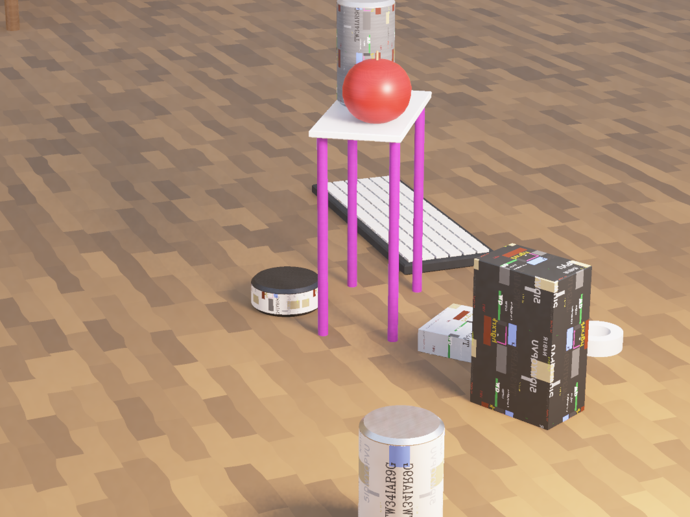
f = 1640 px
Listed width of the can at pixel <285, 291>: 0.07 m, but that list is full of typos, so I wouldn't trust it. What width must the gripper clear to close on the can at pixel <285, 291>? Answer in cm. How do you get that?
Depth ~ 193.2 cm
Edges: (251, 291), (317, 291)
Apparent size = 317 - 251 = 66 px
Actual size = depth * apparent size / focal length = 193.2 * 66 / 1640 = 7.8 cm
